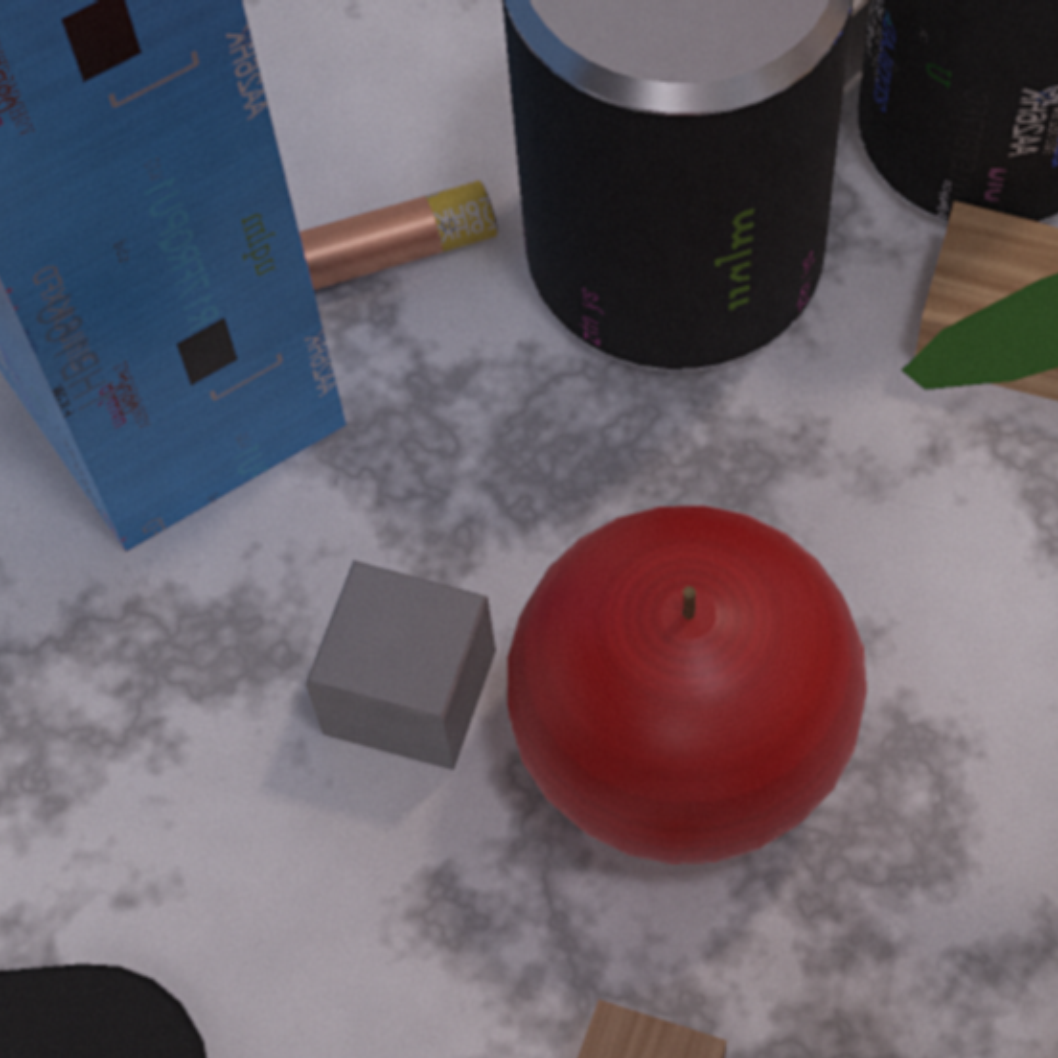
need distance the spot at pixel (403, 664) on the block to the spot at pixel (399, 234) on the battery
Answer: 122 millimetres
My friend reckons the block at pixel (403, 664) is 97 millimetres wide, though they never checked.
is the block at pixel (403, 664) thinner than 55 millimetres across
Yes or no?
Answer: yes
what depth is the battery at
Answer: 578 millimetres
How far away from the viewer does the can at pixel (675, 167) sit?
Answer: 503 millimetres
